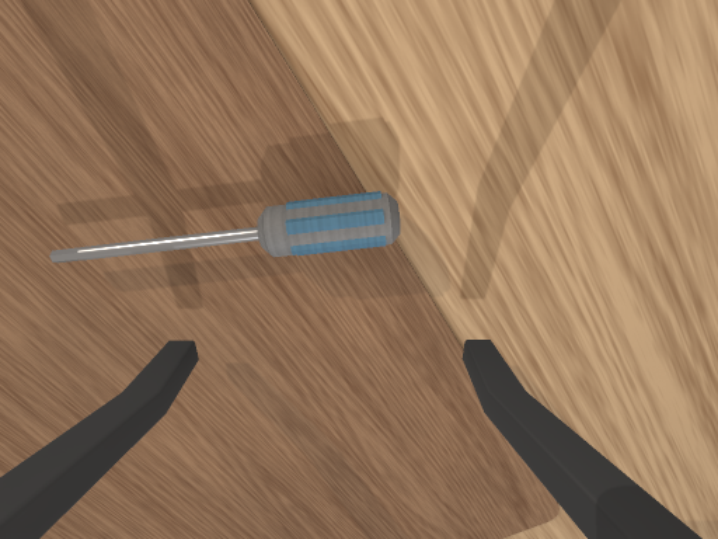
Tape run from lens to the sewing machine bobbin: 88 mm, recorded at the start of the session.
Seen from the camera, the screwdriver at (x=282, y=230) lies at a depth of 113 mm.
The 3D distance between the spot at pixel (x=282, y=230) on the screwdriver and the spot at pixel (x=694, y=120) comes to 136 mm.
